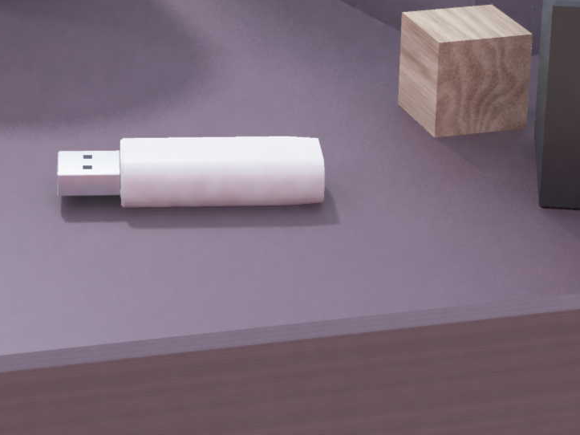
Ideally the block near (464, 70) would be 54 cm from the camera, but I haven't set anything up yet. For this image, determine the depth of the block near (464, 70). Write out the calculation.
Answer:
Physical size ≈ 2.8 cm
Edge pixels: (399, 68), (530, 73)
Size in the image = √((530 − 399)² + (73 − 68)²) = 131 px
Focal length ≈ 2050 px
Depth = focal length × physical size ÷ size in the image = 2050 × 2.8 ÷ 131 = 43.8 cm
